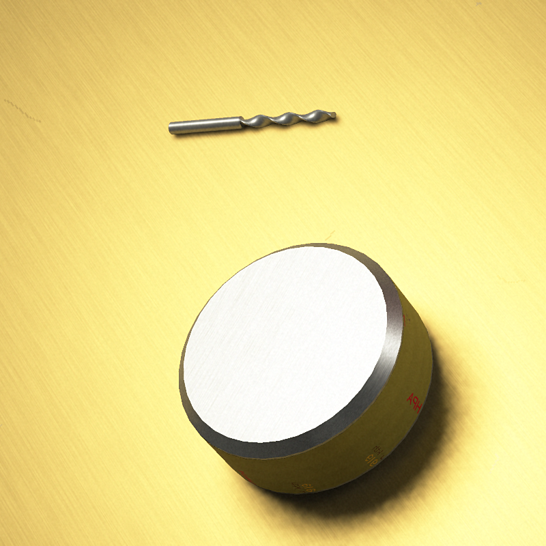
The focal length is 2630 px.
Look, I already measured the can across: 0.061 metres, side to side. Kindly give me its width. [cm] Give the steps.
Actual span ≈ 6.1 cm, as given
There's nothing to calculate: the width is 6.1 cm.
